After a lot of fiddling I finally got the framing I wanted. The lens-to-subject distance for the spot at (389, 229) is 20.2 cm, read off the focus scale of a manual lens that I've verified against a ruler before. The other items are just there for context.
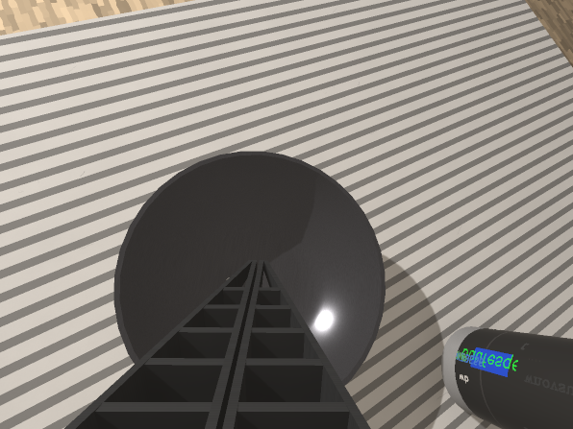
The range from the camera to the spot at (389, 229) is 20.2 cm.
